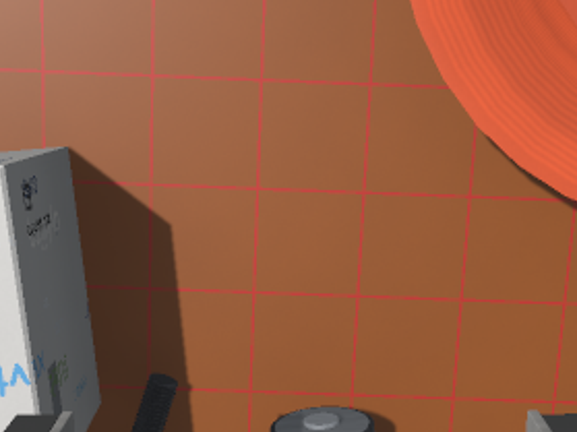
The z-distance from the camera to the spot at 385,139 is 22.4 centimeters.
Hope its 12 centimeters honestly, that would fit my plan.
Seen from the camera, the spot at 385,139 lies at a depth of 22.4 centimeters.
